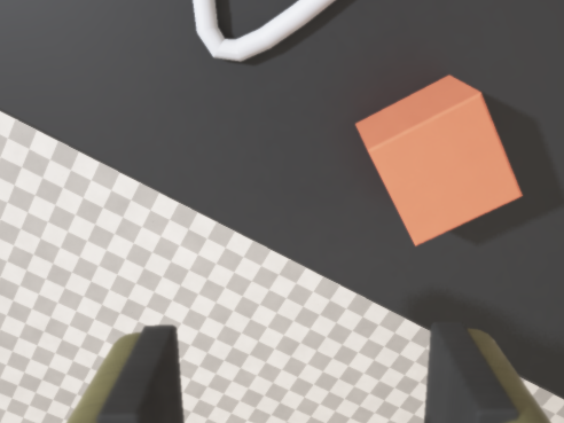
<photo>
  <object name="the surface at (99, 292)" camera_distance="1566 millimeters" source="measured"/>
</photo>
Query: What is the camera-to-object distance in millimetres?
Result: 1566 millimeters
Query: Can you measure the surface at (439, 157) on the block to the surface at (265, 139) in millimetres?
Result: 75 millimeters
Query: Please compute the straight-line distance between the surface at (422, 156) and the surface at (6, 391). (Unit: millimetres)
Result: 1837 millimeters
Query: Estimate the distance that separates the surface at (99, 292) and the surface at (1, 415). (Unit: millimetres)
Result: 562 millimeters
